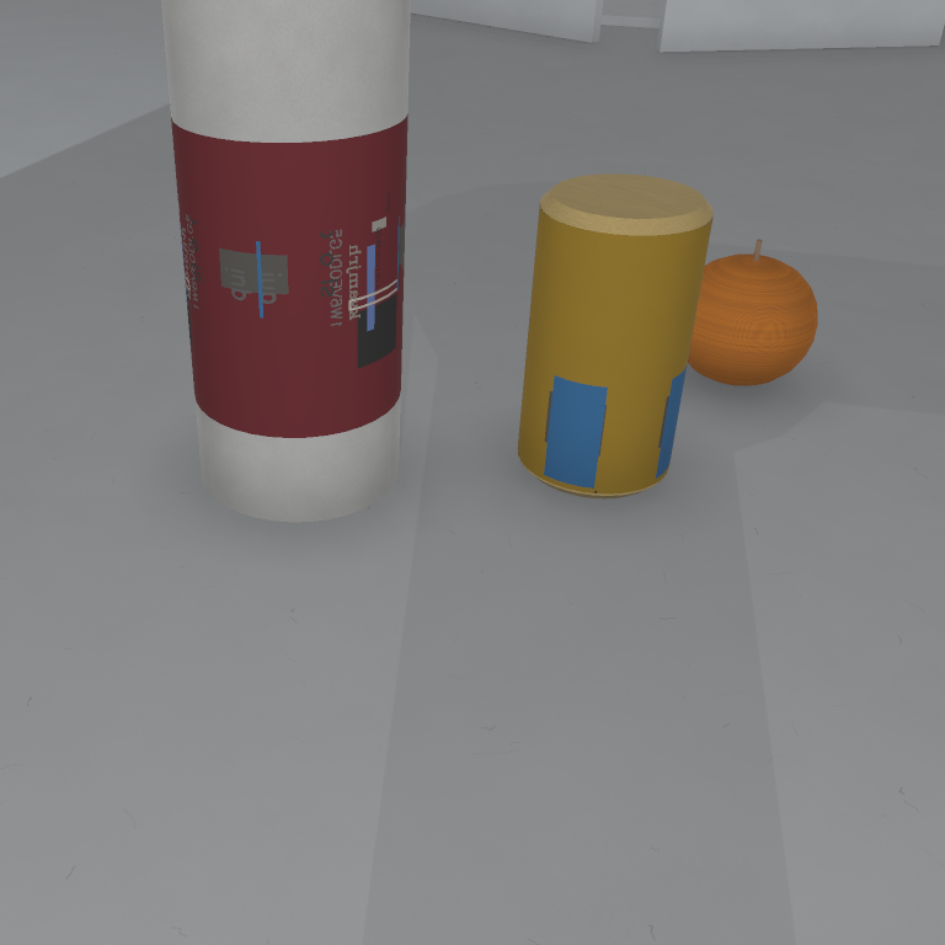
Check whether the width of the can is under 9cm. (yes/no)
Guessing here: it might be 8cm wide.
yes
